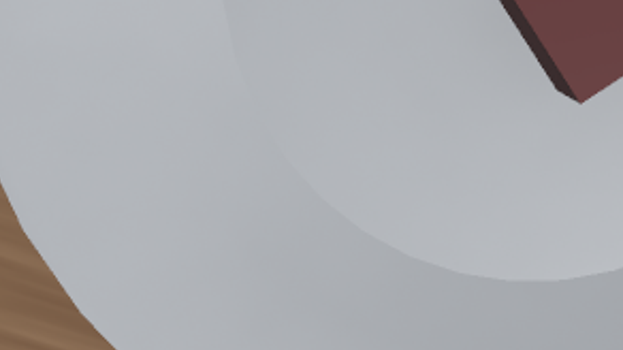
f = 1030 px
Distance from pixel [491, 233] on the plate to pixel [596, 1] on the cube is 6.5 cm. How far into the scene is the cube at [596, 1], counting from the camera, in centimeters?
Roughly 20.5 cm
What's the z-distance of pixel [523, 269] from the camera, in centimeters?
Roughly 24.6 cm
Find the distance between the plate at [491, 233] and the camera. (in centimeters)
Roughly 24.5 cm
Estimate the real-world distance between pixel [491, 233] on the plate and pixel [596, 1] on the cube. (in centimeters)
6.5 cm
